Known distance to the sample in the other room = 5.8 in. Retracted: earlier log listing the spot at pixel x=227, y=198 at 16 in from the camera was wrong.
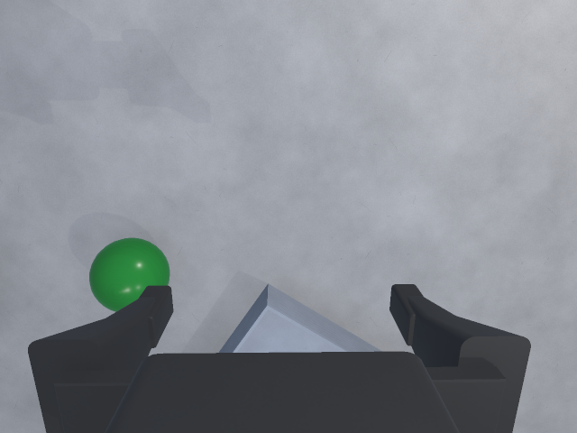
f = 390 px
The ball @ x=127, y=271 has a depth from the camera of 10.7 in.
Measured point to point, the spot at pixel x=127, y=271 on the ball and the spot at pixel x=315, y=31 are 8.5 in apart.
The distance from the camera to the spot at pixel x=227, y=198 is 12.3 in.
